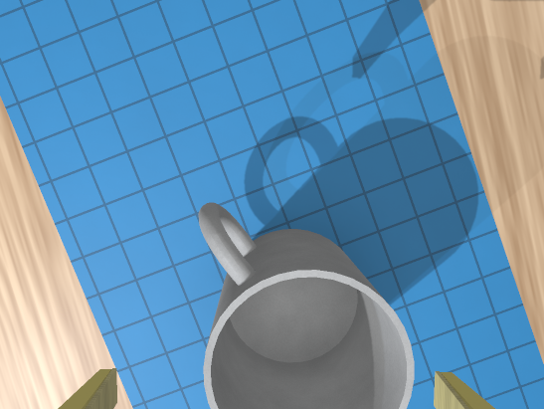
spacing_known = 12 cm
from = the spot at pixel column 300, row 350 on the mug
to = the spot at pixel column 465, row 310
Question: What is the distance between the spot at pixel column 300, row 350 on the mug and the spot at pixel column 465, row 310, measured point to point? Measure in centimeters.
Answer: 12

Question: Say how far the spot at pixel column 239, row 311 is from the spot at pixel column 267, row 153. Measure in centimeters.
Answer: 11

